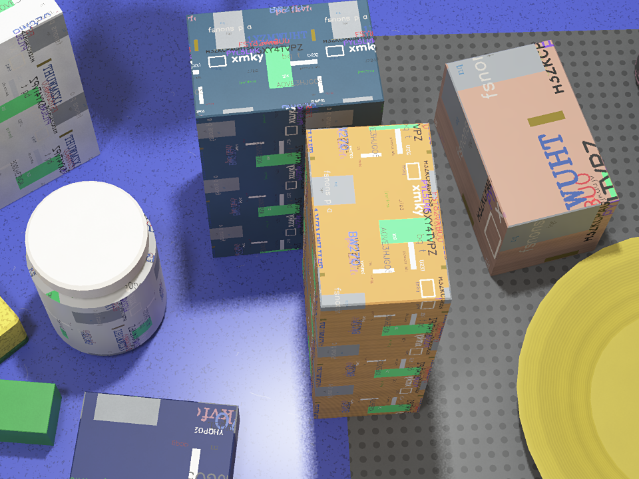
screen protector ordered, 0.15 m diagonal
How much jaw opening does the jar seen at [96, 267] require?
0.07 m.
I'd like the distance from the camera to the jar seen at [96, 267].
0.697 m.
